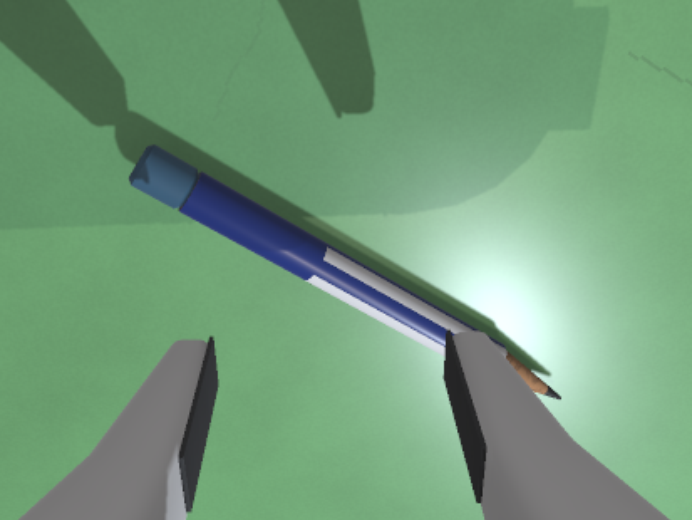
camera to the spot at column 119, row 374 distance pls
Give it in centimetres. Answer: 15.7 cm
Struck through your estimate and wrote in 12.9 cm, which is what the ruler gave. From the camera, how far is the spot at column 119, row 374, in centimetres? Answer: 12.9 cm
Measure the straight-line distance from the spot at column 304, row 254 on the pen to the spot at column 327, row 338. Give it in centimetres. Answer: 2.4 cm
